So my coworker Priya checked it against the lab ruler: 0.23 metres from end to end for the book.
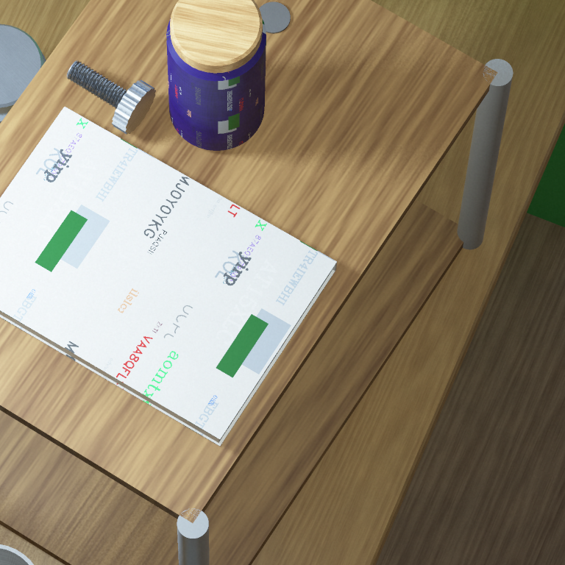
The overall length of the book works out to 0.23 metres.
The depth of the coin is 2.5 metres.
